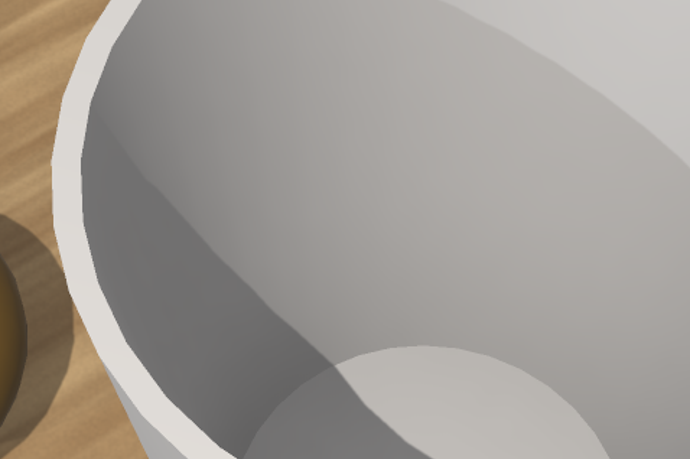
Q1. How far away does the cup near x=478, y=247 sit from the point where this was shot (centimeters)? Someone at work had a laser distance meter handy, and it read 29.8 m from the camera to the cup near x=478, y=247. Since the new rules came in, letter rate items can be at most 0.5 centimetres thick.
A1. It looks closer to 29.8 centimetres, so I'd double-check that 29.8 m.

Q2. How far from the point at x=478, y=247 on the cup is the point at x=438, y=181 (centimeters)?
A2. 1.5 centimetres

